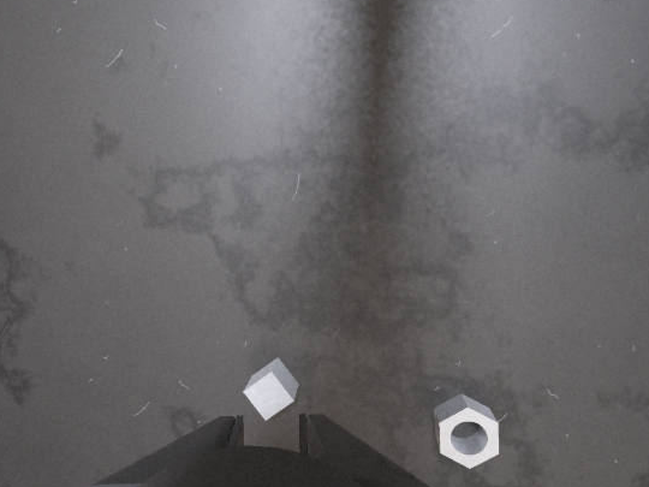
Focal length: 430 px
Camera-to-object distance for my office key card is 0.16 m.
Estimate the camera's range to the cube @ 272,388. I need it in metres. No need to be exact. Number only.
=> 0.25
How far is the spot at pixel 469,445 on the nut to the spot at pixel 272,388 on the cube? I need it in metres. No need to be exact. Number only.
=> 0.12
